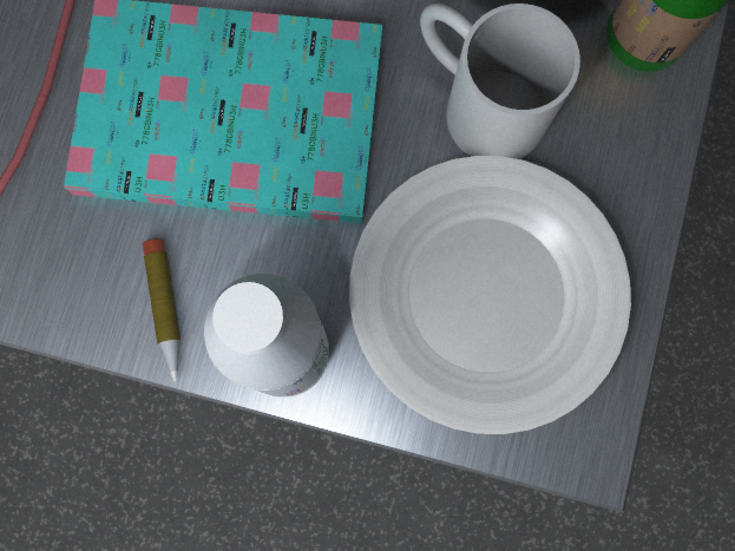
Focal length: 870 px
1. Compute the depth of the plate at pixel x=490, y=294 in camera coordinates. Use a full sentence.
The depth of the plate at pixel x=490, y=294 is 54.6 centimeters.
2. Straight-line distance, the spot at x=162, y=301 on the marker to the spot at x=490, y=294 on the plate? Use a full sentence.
In the real scene, the spot at x=162, y=301 on the marker and the spot at x=490, y=294 on the plate are separated by 20.4 centimeters, point to point.
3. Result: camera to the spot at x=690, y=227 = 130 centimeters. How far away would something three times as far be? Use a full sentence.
That would be 390 centimeters.
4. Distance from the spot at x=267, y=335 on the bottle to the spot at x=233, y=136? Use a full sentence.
The segment joining the spot at x=267, y=335 on the bottle and the spot at x=233, y=136 has a length of 21.3 centimeters.
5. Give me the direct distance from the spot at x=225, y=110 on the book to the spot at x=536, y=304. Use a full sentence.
The spot at x=225, y=110 on the book and the spot at x=536, y=304 are 22.9 centimeters apart.
